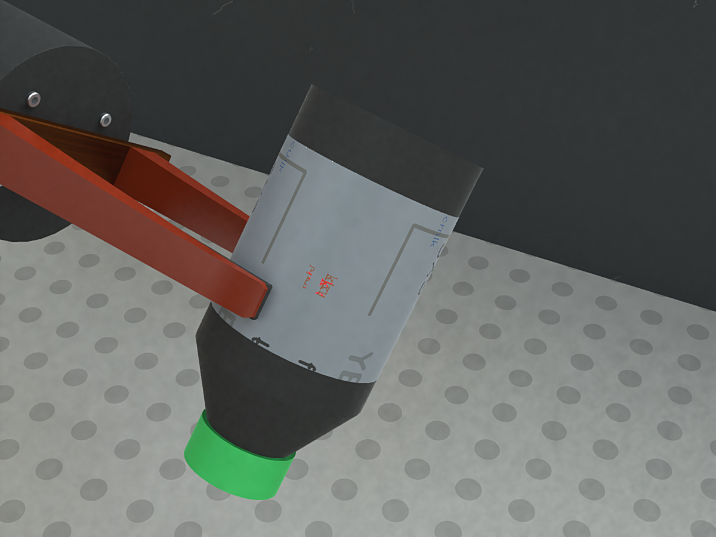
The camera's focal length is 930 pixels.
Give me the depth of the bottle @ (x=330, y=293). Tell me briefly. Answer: It's about 23.7 cm away.
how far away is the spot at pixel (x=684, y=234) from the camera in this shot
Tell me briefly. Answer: Its depth is about 50.2 cm.
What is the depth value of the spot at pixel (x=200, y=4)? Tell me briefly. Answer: Close to 55.4 cm.
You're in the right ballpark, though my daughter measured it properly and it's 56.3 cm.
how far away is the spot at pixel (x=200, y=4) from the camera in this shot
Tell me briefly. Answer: The camera is 56.3 cm from the spot at pixel (x=200, y=4).
